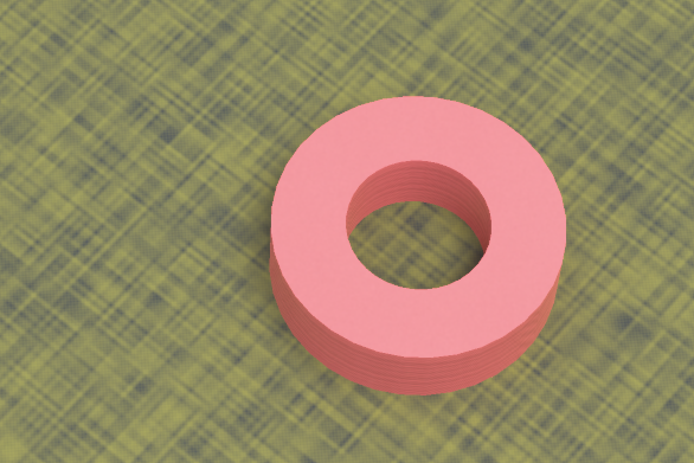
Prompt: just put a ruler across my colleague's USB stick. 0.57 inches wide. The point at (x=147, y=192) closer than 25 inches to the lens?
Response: no

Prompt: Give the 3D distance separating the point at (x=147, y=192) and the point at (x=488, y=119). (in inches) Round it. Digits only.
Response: 3

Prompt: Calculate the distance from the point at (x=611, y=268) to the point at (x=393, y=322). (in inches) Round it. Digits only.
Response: 2

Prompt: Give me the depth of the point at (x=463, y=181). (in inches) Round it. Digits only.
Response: 30

